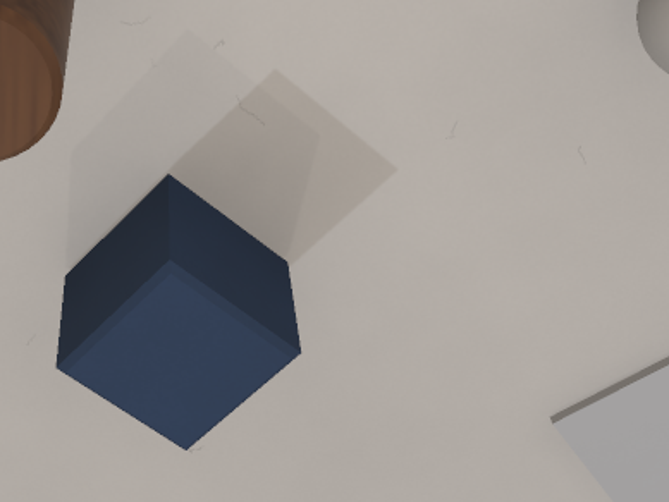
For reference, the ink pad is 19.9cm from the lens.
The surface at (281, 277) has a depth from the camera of 24.3cm.
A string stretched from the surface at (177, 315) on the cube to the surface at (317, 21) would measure 5.7cm.
